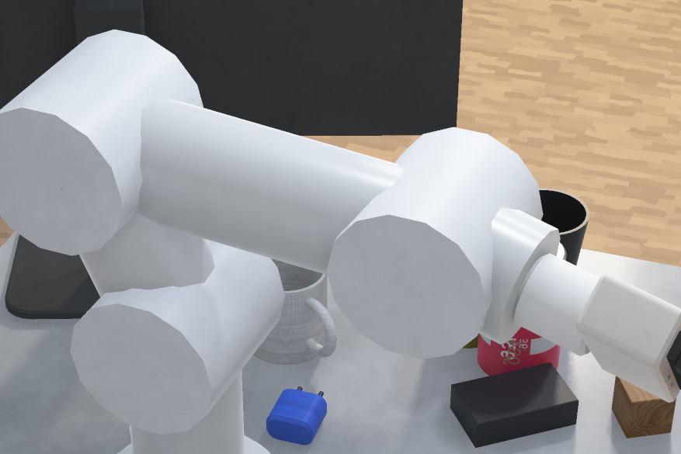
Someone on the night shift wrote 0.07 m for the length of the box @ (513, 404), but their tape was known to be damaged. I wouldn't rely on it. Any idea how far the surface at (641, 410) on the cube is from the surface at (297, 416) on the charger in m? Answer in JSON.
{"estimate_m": 0.28}
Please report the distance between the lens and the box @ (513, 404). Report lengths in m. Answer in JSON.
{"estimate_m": 1.39}
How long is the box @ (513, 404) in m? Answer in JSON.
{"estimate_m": 0.1}
